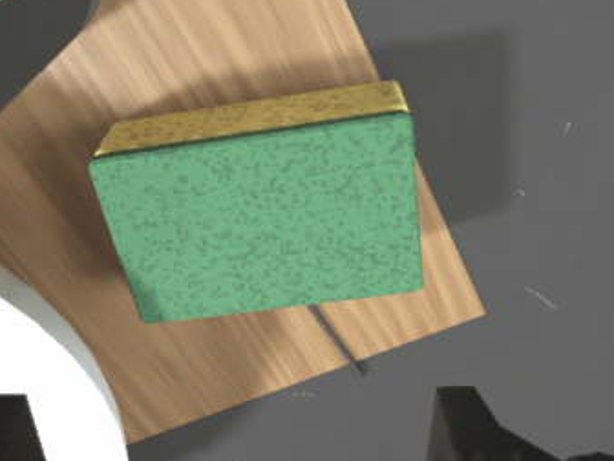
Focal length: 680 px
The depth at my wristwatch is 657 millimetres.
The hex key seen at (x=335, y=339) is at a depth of 275 millimetres.
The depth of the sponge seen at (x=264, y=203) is 209 millimetres.
